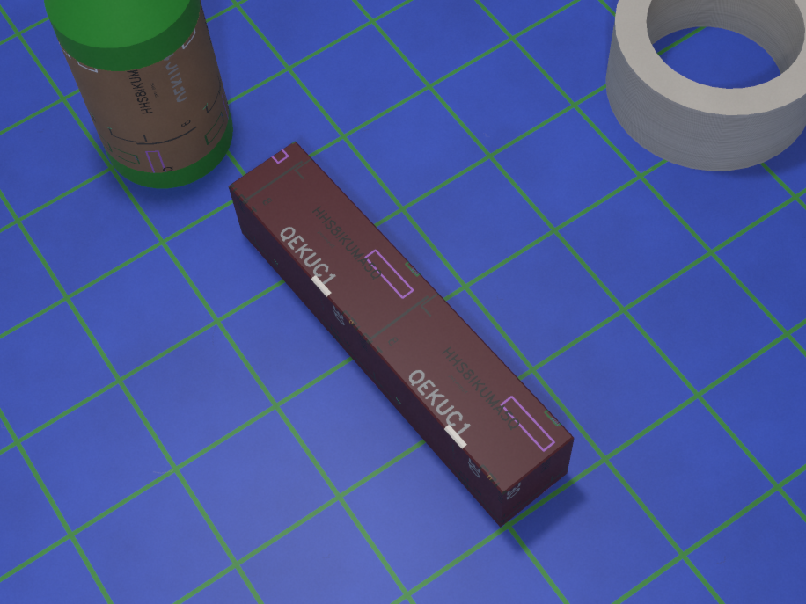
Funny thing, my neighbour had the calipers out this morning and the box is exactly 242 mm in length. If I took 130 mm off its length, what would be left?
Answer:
112 mm
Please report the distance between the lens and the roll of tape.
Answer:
754 mm
